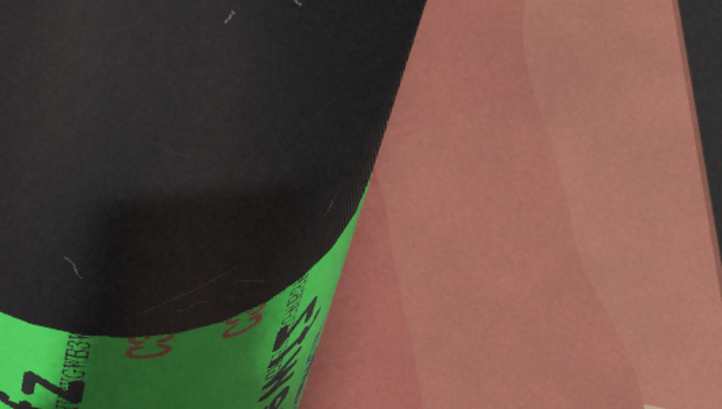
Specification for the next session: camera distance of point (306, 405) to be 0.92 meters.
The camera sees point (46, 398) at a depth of 0.572 meters.
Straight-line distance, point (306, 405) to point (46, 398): 0.16 meters.
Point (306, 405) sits 0.727 meters from the camera.
